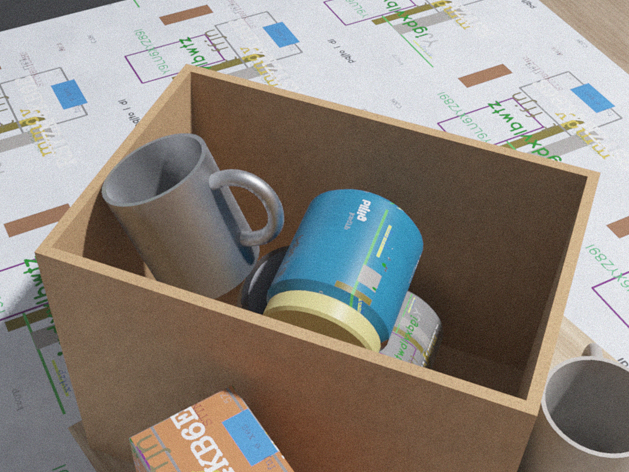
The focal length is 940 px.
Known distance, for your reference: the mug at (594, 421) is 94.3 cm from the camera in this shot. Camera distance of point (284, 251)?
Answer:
~88.2 cm
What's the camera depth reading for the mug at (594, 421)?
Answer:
94.3 cm
